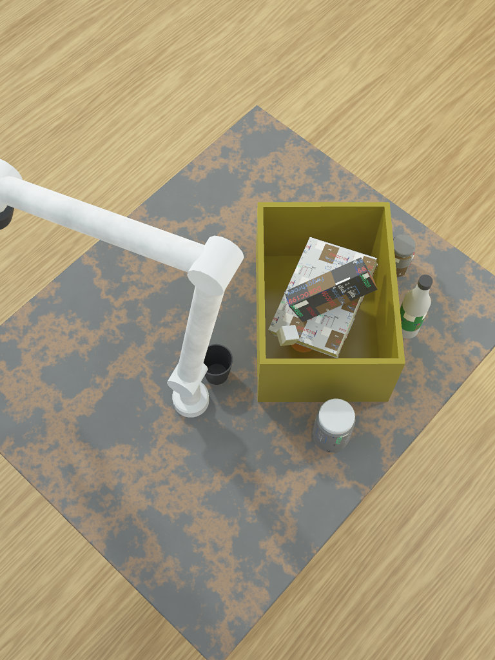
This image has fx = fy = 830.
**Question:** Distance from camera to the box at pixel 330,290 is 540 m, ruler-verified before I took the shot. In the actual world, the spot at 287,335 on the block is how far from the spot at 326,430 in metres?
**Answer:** 0.22 m.

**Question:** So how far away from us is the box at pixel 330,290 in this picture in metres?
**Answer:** That 540 m doesn't fit this picture. I'd estimate 1.74 m.

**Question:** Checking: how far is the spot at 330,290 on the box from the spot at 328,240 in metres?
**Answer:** 0.3 m.

